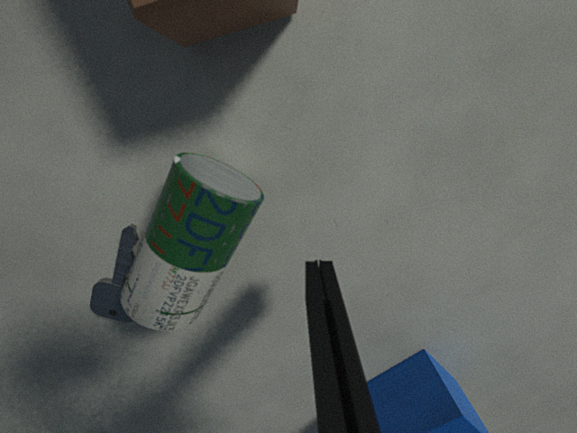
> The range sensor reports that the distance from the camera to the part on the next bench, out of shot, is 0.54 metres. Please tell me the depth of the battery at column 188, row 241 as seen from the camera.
Maybe 0.084 metres.
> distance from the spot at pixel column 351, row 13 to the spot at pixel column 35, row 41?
I'd say 0.107 metres.
